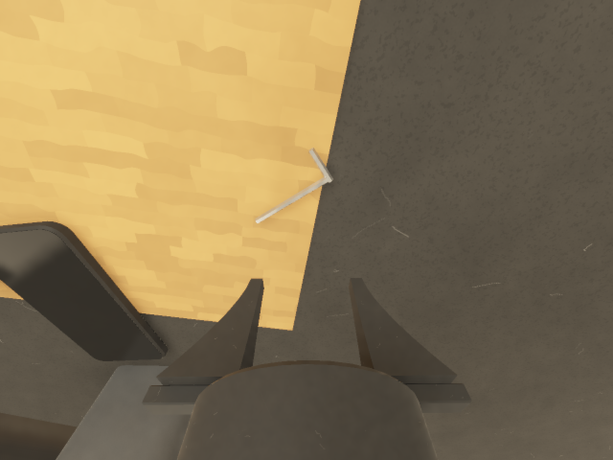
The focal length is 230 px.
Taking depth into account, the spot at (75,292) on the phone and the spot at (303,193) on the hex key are 190 mm apart.
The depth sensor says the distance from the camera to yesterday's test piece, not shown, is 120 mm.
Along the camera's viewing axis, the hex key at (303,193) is 130 mm out.
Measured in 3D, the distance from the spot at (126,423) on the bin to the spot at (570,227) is 377 mm.
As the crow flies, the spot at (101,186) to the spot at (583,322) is 368 mm.
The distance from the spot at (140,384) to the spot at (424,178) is 320 mm.
